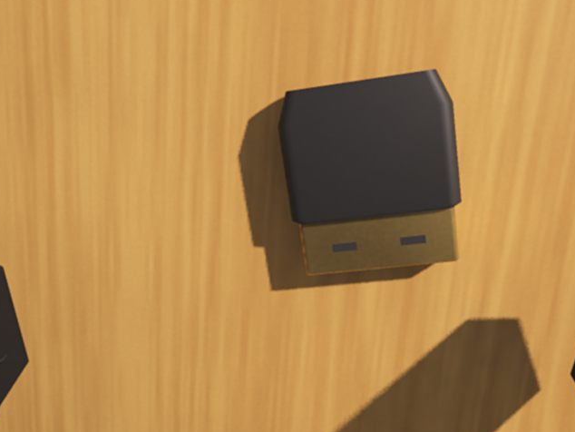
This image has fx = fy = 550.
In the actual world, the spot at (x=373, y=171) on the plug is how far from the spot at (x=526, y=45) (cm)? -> about 3.5 cm
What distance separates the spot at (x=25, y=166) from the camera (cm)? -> about 11.6 cm
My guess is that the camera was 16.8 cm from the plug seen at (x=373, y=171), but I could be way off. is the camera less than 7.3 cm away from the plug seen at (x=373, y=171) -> nope
